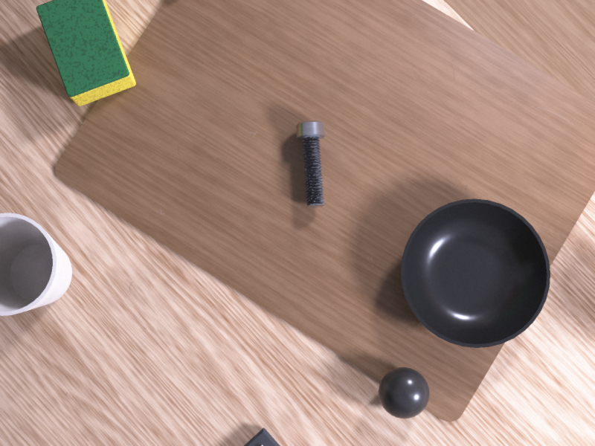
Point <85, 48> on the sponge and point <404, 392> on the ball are 399 mm apart.
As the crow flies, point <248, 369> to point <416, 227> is 190 mm.
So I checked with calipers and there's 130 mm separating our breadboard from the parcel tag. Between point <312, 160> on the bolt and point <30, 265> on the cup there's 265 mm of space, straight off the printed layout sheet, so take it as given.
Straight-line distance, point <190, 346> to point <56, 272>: 144 mm.
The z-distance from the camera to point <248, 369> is 820 mm.
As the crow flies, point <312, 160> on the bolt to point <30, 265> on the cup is 265 mm.
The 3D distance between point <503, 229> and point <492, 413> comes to 159 mm.
